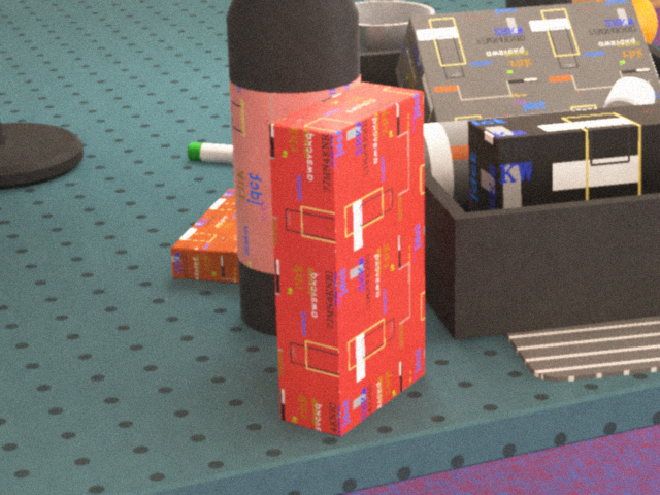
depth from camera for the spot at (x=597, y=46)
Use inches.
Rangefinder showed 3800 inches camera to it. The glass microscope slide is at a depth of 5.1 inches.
3800 inches can't be right. It looks like about 47.3 inches.

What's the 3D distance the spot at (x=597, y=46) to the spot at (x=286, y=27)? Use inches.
roughly 15 inches

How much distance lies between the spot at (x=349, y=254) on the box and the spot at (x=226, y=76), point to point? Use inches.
roughly 28.4 inches

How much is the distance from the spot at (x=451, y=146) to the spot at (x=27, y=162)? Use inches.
roughly 13.3 inches

